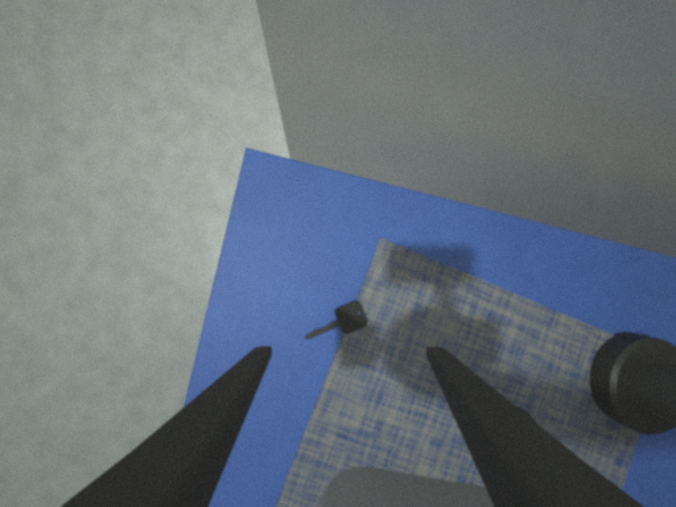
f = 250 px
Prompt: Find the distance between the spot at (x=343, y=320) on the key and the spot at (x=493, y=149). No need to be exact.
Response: 30cm

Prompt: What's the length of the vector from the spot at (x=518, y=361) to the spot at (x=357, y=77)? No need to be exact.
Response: 32cm

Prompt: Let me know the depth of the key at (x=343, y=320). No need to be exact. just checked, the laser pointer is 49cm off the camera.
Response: 22cm

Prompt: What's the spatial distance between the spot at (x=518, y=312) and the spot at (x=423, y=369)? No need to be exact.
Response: 11cm

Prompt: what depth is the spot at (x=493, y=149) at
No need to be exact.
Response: 33cm

